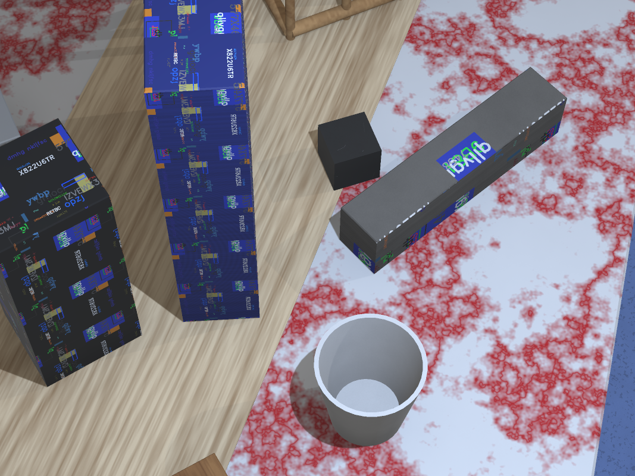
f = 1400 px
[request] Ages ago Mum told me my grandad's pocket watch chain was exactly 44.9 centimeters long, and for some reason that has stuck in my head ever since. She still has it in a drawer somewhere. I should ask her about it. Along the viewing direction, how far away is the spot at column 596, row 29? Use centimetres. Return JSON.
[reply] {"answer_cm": 112.4}
